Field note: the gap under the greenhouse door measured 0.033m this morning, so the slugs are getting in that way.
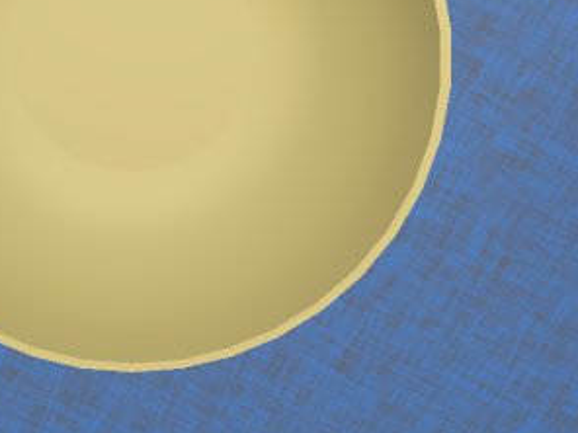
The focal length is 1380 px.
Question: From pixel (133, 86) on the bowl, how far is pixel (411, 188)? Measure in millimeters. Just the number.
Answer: 93

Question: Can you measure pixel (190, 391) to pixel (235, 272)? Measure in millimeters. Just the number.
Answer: 61

